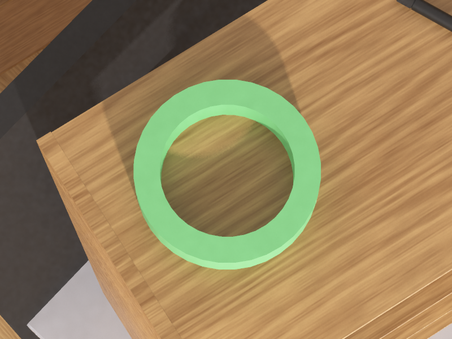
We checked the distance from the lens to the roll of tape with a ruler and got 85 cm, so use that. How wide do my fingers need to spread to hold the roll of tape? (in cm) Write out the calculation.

Depth: about 85.0 cm (from the question)
Edge pixels: (133, 174), (320, 174)
Apparent size = 320 - 133 = 187 px
Focal length: about 1860 px
True size = depth * apparent size / focal length = 85.0 * 187 / 1860 = 8.5 cm
